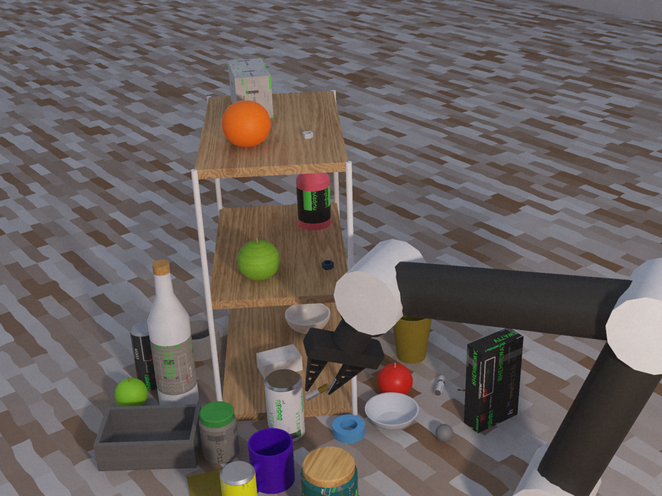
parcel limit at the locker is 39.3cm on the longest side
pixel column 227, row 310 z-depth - 200.9cm
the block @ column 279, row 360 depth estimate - 173.6cm
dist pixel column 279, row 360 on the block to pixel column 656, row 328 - 84.7cm
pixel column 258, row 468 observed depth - 143.3cm
